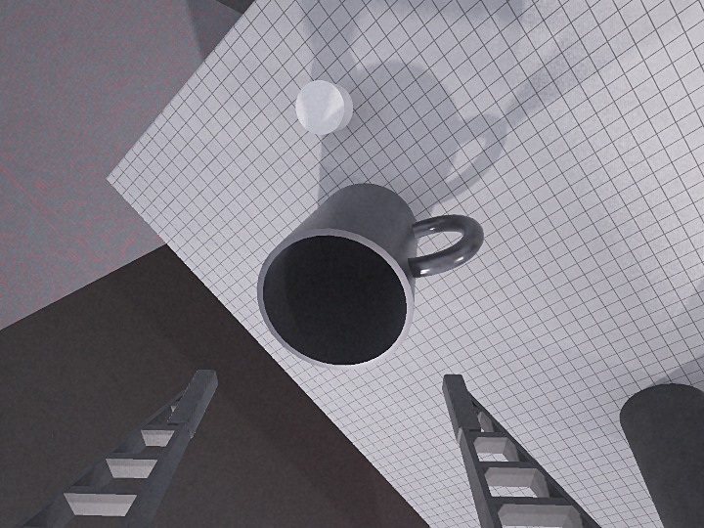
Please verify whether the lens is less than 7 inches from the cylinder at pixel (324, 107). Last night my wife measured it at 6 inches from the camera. yep
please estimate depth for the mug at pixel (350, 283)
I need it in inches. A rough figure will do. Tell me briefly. Depth: 8 inches.
